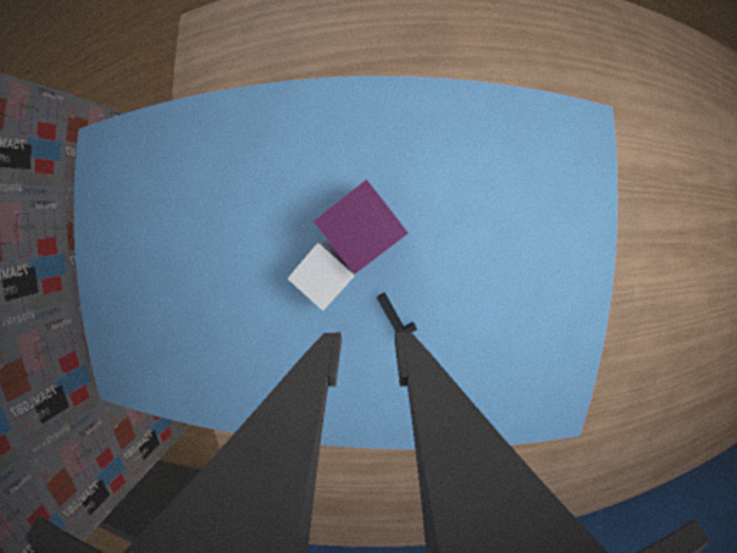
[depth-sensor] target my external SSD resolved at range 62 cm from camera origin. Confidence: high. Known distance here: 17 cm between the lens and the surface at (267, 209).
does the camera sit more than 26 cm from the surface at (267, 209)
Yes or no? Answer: No.
